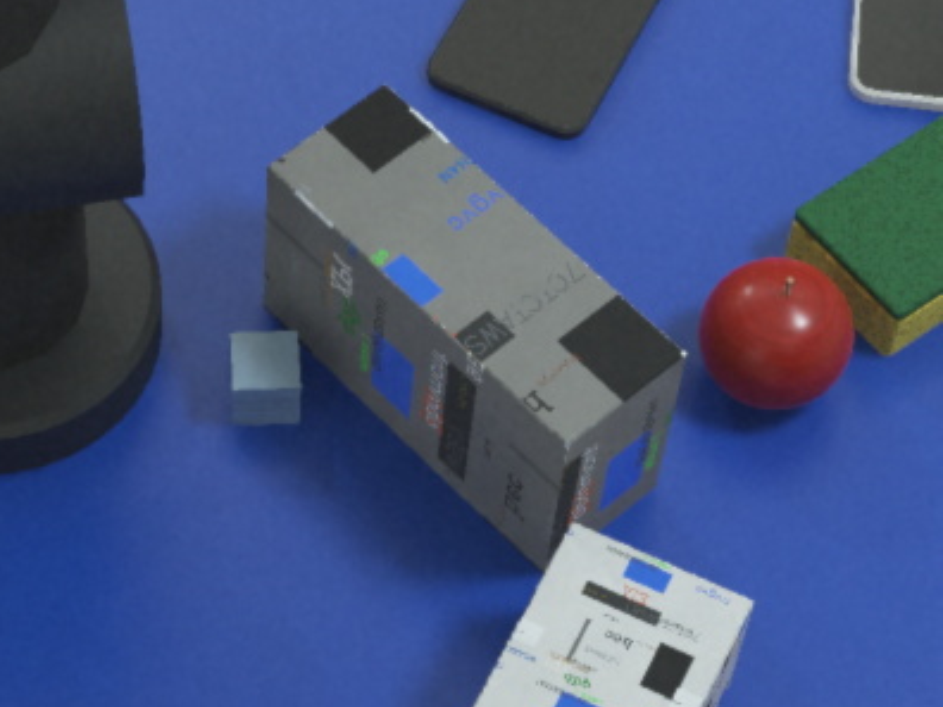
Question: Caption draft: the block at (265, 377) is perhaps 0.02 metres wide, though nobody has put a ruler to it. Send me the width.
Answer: 0.03 metres.

